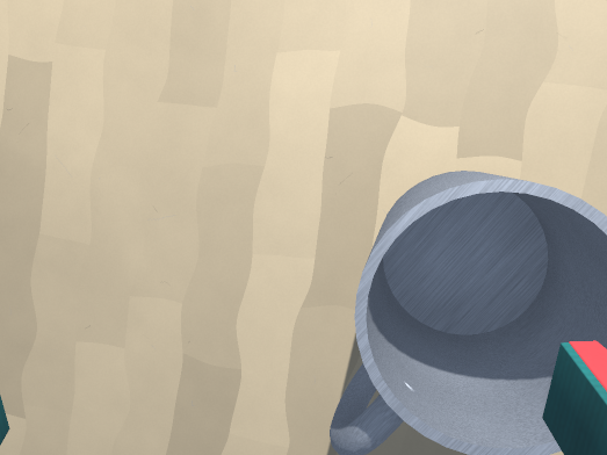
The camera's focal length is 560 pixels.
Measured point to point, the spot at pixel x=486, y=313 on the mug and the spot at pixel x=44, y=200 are 21 cm apart.
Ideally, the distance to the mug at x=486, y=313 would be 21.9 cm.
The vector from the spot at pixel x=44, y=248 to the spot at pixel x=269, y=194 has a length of 11.7 cm.
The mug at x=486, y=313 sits 23.4 cm from the camera.
